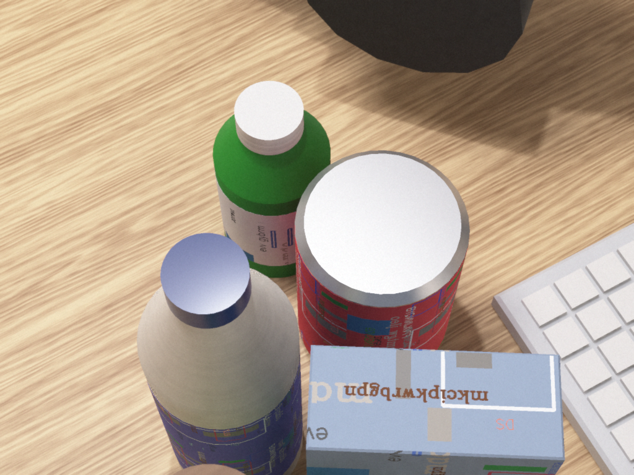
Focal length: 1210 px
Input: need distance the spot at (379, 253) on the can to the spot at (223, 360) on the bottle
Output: roughly 4in
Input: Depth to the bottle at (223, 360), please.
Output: roughly 16.8in
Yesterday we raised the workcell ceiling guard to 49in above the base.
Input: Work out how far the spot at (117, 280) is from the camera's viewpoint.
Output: roughly 24.2in
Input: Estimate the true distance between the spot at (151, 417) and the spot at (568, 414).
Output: roughly 7.9in
